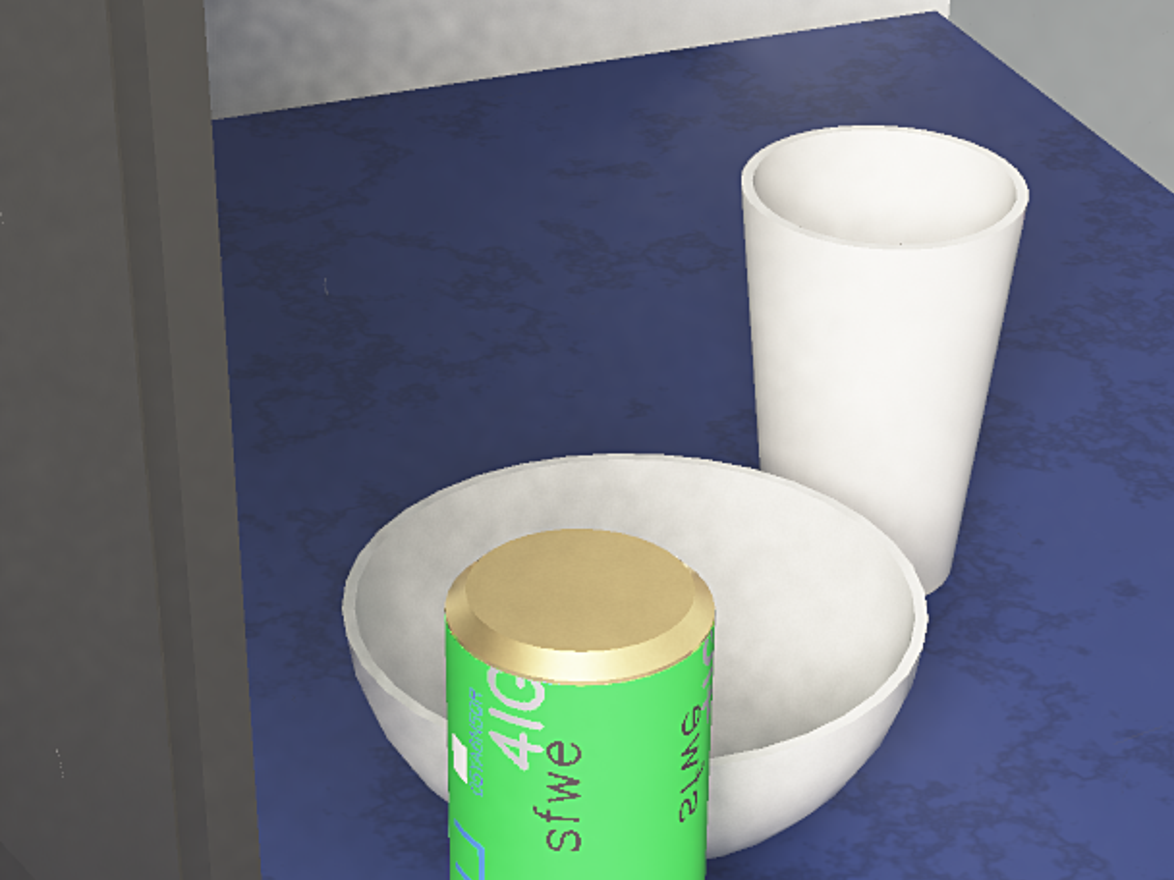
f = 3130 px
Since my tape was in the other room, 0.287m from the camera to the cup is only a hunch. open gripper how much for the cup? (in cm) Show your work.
Depth ≈ 82.5 cm
Edges: (752, 326), (990, 376)
Size in pixels = √((990 − 752)² + (376 − 326)²) = 243 px
Physical size = depth × size in pixels ÷ focal length = 82.5 × 243 ÷ 3130 = 6.4 cm
